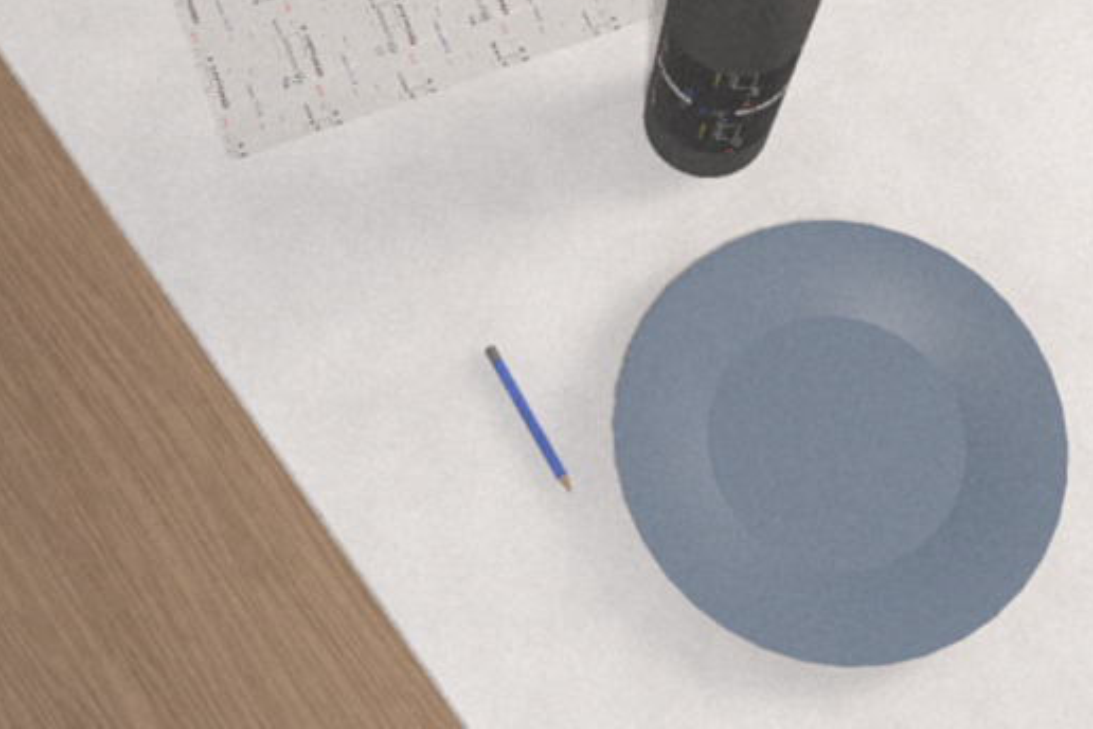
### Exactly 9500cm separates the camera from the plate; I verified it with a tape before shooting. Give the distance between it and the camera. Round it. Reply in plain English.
Roughly 105cm. The 9500cm figure must have the wrong number or unit.

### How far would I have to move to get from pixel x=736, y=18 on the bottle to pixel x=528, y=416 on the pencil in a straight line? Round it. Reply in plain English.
About 27cm apart.

